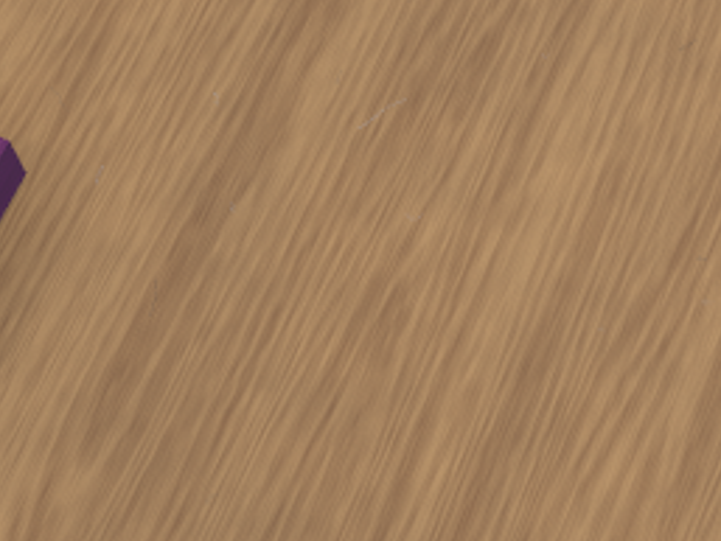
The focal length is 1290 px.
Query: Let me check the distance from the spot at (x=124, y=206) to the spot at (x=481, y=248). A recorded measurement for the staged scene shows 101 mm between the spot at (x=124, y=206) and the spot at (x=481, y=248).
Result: 101 mm
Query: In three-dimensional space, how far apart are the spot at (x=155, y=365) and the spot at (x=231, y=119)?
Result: 78 mm
